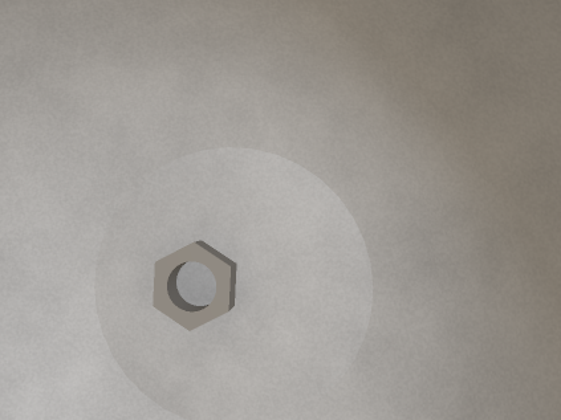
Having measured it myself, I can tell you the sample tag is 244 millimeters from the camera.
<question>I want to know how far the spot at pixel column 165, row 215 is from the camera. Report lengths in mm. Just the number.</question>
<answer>178</answer>
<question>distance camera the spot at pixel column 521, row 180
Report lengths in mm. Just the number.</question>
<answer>146</answer>
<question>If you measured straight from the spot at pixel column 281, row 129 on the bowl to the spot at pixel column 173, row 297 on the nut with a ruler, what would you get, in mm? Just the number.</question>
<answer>51</answer>
